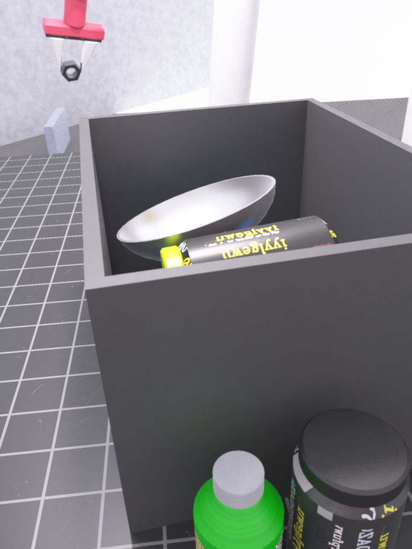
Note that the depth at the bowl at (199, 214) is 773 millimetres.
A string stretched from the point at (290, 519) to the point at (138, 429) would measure 161 millimetres.
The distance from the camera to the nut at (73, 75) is 1579 millimetres.
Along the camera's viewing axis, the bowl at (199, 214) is 773 millimetres out.
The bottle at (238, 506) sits 386 millimetres from the camera.
